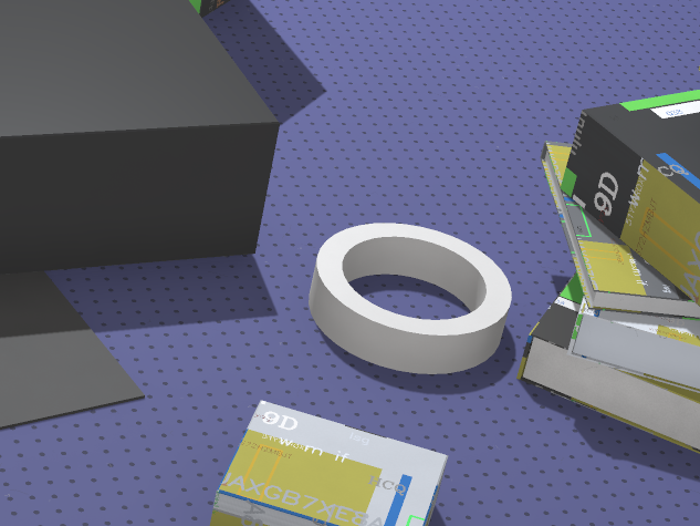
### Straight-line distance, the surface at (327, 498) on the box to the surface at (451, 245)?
0.245 meters

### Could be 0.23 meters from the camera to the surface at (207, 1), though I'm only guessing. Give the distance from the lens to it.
1.359 meters

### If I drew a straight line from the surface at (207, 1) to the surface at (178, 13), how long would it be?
0.184 meters

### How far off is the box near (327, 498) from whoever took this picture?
0.933 meters

